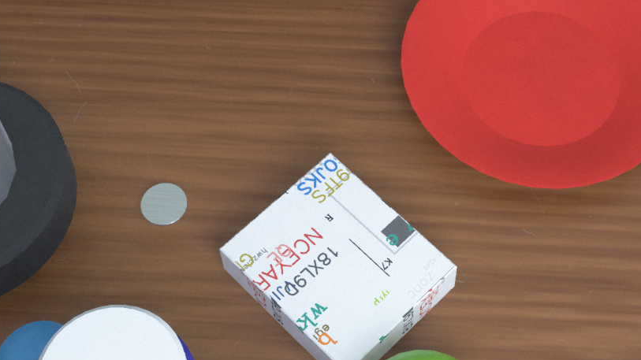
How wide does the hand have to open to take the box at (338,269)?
roughly 93 mm
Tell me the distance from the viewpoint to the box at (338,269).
Close to 642 mm.
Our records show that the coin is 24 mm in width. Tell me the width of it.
From what you told me, 24 mm.
